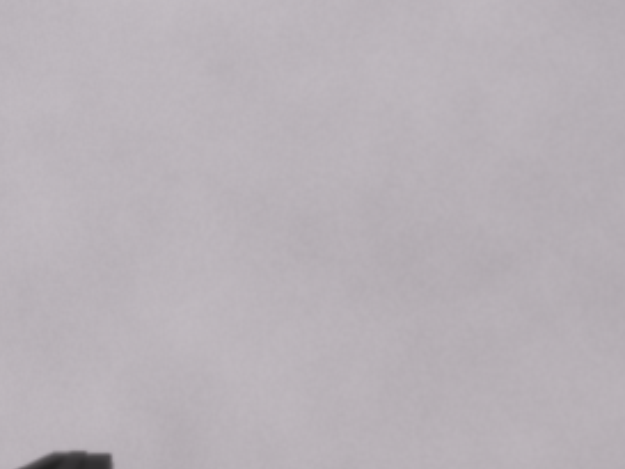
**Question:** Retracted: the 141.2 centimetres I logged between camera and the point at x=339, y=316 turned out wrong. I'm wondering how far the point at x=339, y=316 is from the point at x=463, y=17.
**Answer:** 5.2 centimetres

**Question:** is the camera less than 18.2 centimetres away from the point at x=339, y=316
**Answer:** no

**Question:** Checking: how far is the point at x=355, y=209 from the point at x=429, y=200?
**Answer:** 1.2 centimetres

